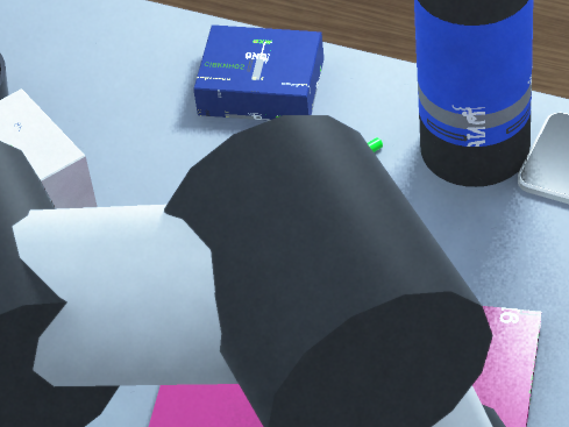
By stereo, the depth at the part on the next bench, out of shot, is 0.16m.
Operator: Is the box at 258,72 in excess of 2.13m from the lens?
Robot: No.
